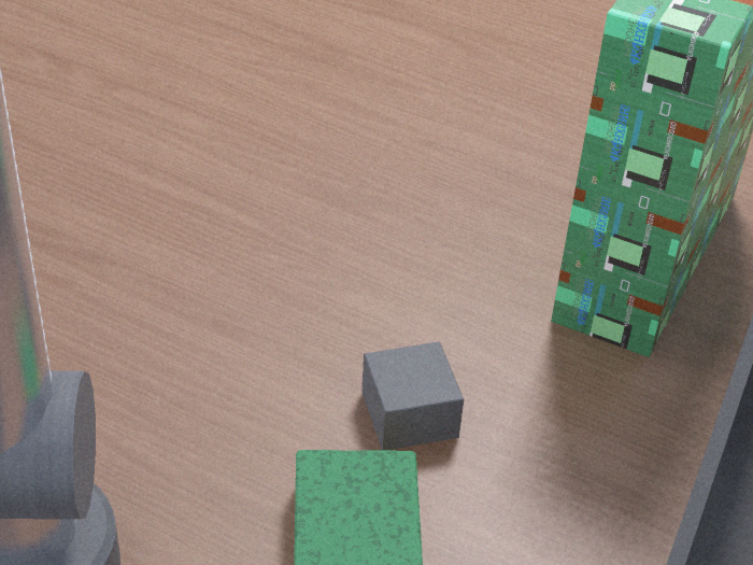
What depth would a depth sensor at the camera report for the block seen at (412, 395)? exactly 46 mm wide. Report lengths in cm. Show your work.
Actual size ≈ 4.6 cm, as given
Endpoints: (366, 403), (458, 388)
Size in the image = sqrt((458 - 366)^2 + (403 - 388)^2) = 93 px
Focal length ≈ 1420 px
Distance from the camera = focal length * actual size / size in the image = 1420 * 4.6 / 93 = 70.2 cm
